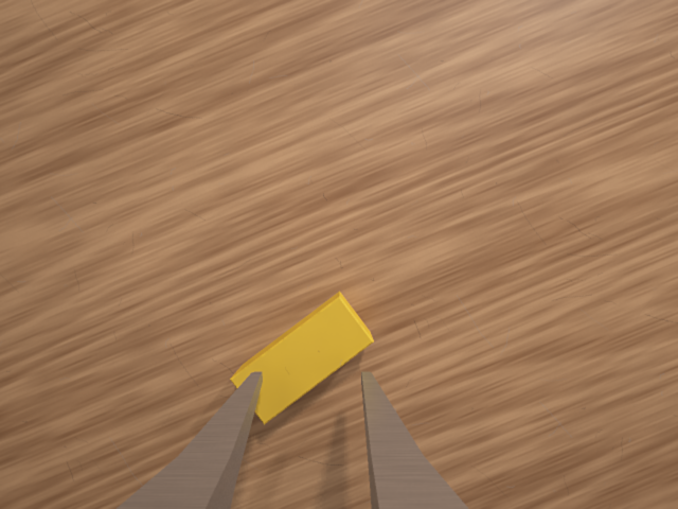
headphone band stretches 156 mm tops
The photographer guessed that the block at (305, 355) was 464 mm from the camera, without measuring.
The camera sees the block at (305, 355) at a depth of 136 mm.
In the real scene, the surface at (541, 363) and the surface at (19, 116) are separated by 280 mm, point to point.
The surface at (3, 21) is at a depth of 156 mm.
